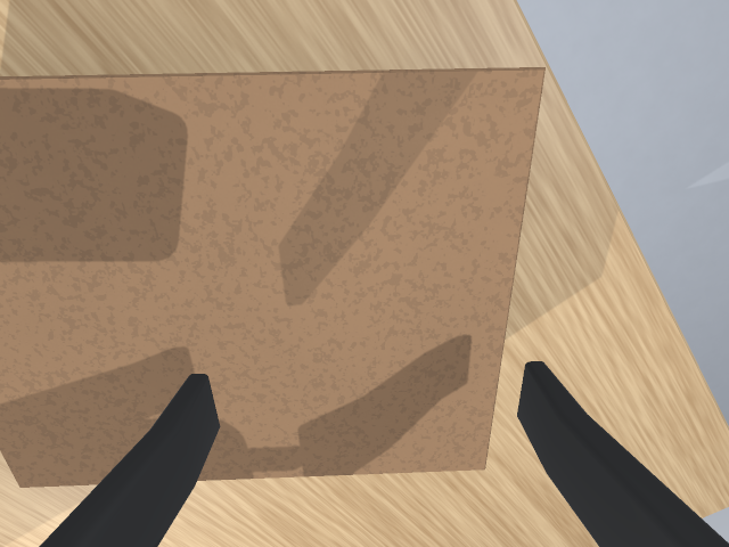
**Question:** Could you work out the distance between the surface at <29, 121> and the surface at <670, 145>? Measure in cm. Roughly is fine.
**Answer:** 137 cm

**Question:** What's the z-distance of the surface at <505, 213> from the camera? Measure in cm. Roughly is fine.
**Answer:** 13 cm

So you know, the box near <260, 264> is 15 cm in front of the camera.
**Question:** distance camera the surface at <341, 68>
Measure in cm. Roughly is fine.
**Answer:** 19 cm

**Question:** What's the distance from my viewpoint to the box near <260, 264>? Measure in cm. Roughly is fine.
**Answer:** 15 cm

